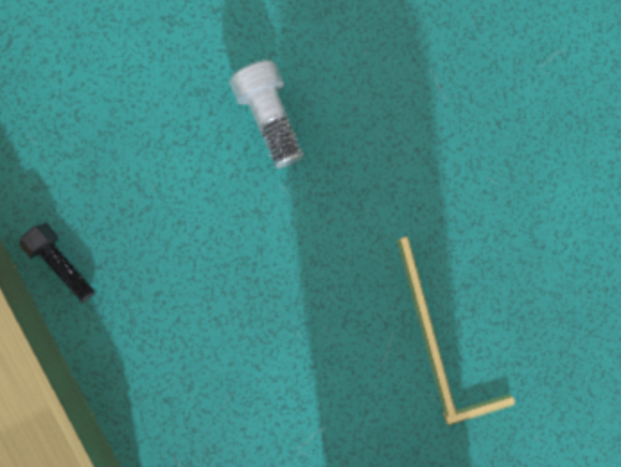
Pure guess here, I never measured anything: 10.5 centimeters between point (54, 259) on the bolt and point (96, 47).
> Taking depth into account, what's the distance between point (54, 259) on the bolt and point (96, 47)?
About 6.8 centimeters.
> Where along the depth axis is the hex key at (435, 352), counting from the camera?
About 22.9 centimeters.
